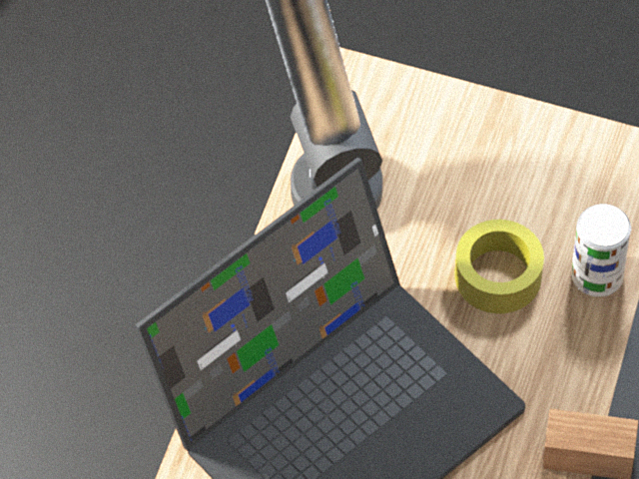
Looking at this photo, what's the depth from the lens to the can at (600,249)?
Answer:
Approximately 3.8m.
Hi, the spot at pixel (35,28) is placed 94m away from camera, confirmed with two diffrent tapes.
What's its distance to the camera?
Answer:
About 4.9m, going by the photo. Is 94m a typo?
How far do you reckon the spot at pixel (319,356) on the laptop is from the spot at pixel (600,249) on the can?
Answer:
~0.4m
